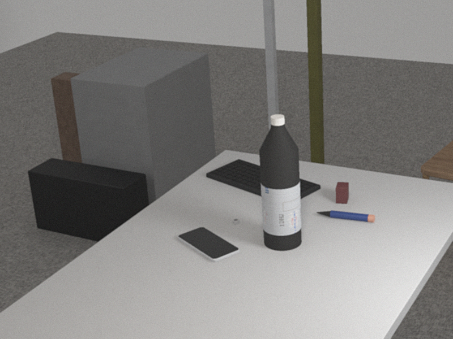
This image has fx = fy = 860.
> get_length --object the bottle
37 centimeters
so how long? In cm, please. 37 centimeters
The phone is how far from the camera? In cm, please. 233 centimeters
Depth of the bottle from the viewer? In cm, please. 222 centimeters
